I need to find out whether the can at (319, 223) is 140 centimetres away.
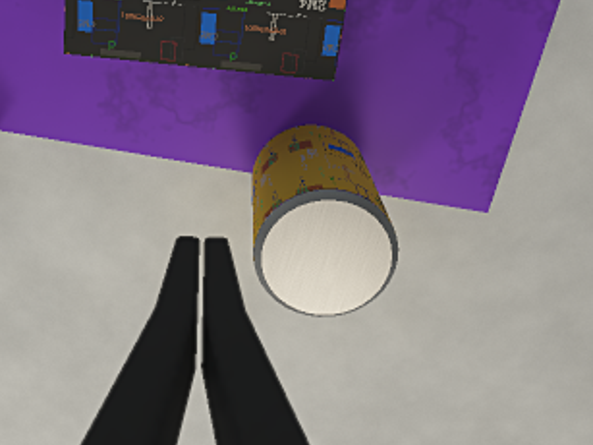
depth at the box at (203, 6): 36 centimetres
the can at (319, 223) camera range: 34.8 centimetres
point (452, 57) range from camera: 42.7 centimetres
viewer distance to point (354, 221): 34.9 centimetres
